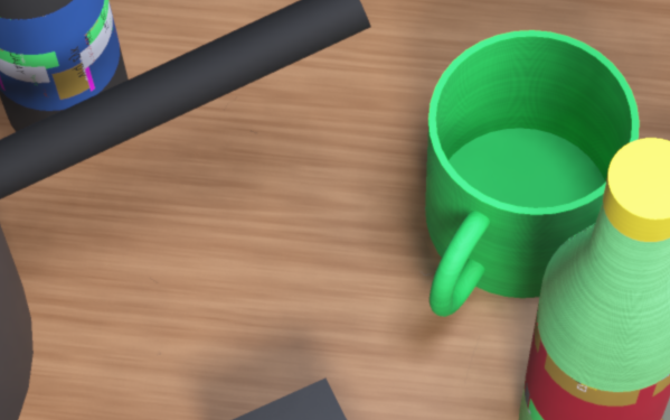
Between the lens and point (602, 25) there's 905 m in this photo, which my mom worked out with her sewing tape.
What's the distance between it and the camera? 905 m can't be right. It looks like about 905 millimetres.
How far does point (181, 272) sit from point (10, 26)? approx. 141 millimetres
